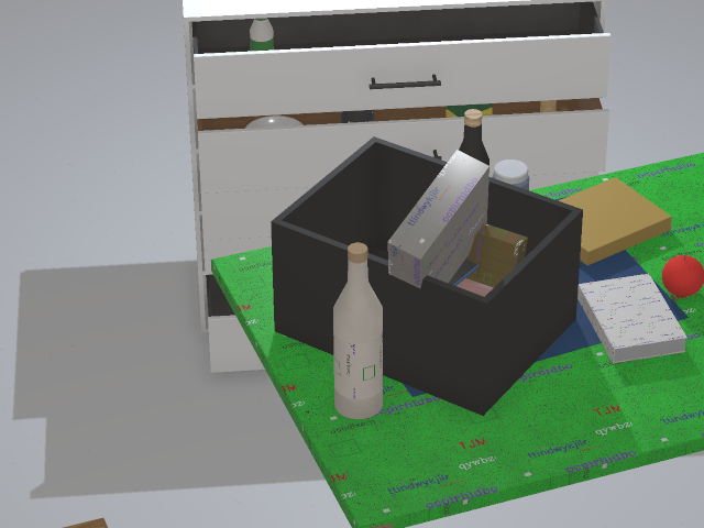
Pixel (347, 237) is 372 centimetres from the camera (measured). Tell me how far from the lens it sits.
372 centimetres.

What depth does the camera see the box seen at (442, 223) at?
336 centimetres.

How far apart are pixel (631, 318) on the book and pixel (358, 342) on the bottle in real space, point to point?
50 centimetres.

